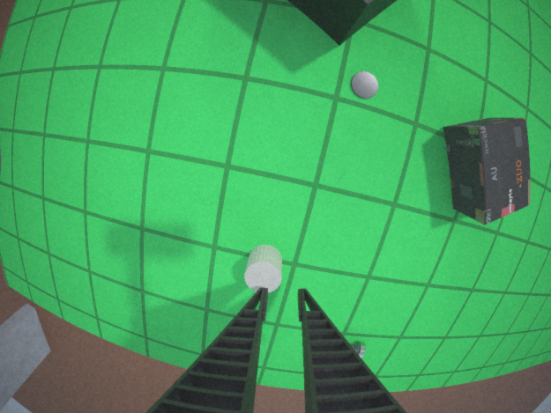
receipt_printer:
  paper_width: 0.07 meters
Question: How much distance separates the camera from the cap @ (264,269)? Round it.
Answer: 0.16 meters

